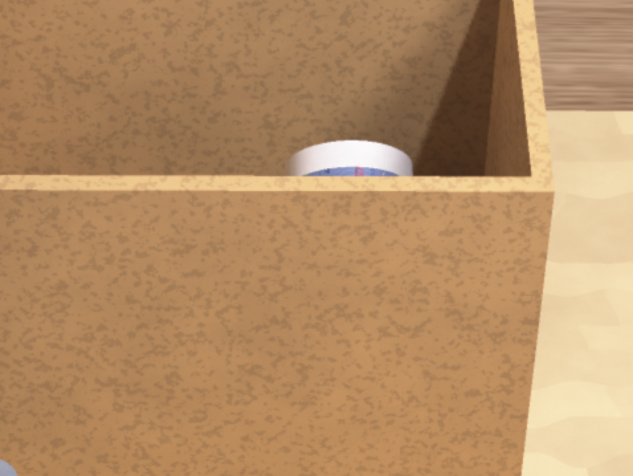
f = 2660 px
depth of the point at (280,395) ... 1.34 m
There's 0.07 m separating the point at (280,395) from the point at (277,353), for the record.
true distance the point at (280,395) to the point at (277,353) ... 0.07 m
